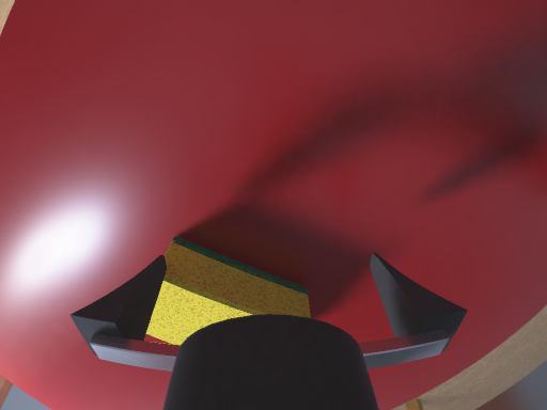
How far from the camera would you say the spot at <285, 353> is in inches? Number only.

2.2

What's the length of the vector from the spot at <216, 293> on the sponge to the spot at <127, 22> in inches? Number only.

6

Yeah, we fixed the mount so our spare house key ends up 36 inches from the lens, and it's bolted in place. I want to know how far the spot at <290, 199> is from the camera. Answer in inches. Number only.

6.1

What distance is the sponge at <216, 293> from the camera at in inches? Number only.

5.7

